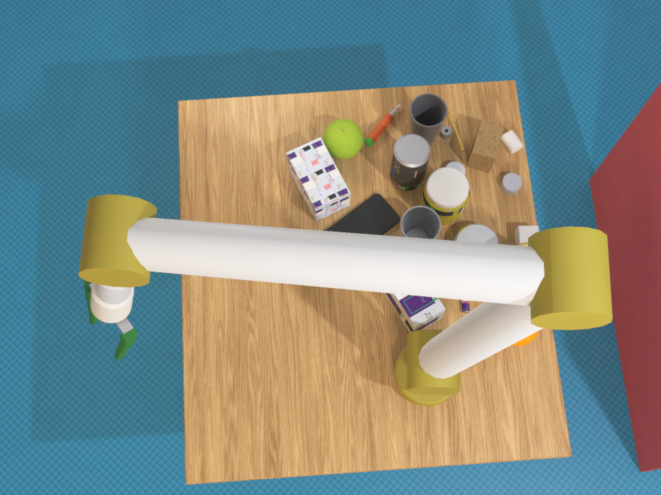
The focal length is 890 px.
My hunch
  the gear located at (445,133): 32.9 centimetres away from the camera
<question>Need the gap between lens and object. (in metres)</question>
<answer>1.707</answer>
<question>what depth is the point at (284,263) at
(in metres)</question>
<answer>1.025</answer>
